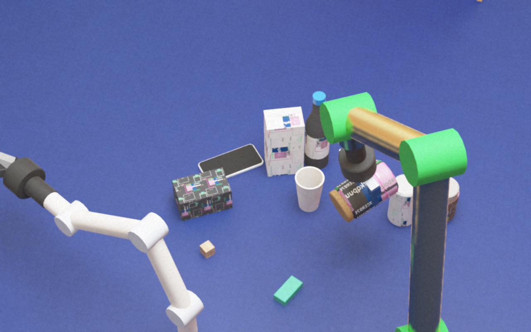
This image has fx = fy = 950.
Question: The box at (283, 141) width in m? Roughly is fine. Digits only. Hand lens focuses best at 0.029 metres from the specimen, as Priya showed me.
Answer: 0.1

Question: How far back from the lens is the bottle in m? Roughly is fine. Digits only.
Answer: 2.3

